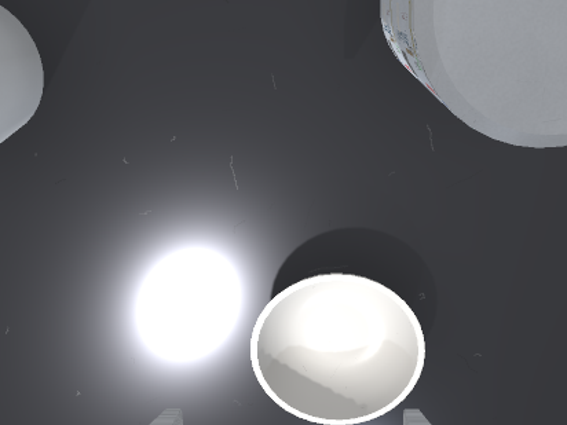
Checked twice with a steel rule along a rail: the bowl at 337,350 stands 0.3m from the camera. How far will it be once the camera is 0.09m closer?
Going by the figure you gave, it's 0.21m.

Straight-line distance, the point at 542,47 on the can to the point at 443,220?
As the crow flies, the point at 542,47 on the can to the point at 443,220 is 0.15m.

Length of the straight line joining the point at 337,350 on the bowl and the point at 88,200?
Going straight from the point at 337,350 on the bowl to the point at 88,200 covers 0.141m.

